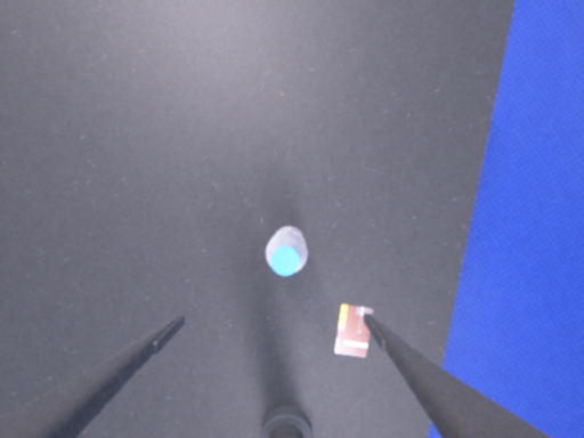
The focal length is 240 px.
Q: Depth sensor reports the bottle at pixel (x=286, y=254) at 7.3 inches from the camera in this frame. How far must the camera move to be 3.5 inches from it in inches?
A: 3.8
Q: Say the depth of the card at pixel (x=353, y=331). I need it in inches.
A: 11.8
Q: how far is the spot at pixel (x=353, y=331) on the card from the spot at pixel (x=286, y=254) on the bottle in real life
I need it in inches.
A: 7
